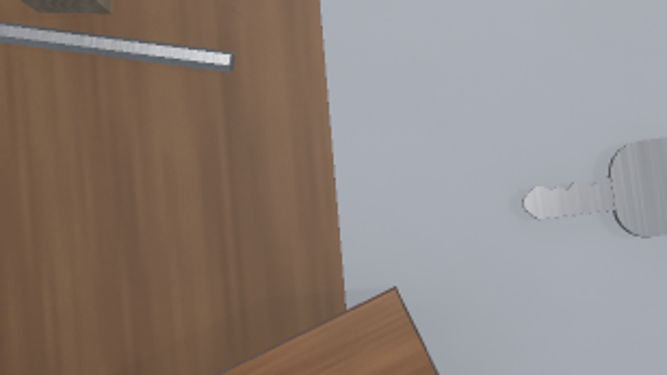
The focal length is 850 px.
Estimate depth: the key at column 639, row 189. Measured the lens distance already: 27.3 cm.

27.3 cm, as you mentioned.

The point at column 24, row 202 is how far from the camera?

29.4 cm.

